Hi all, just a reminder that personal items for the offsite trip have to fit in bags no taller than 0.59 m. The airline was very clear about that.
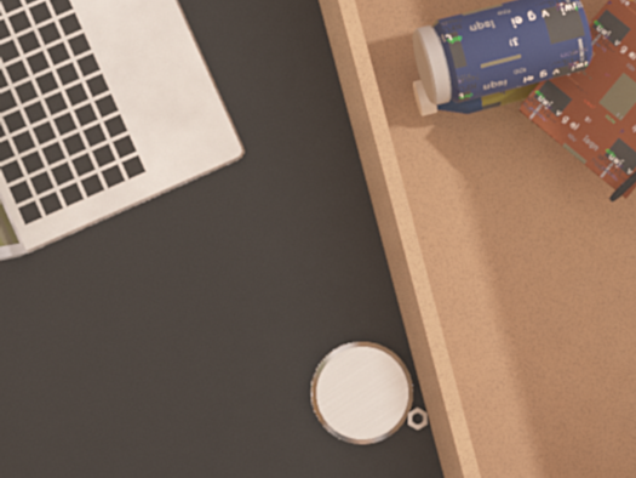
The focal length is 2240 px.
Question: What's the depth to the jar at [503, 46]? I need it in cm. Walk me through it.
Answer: True size ≈ 6.8 cm
Edges: (493, 6), (513, 88)
Size in the image = √((513 − 493)² + (88 − 6)²) = 84 px
Depth = focal length × true size ÷ size in the image = 2240 × 6.8 ÷ 84 = 181.3 cm
